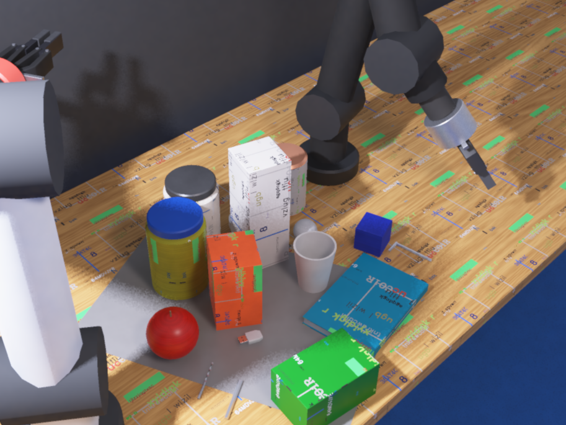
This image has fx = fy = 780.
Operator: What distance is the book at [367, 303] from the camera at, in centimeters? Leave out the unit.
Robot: 117.8
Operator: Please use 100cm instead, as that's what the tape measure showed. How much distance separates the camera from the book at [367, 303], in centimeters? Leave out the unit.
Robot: 100
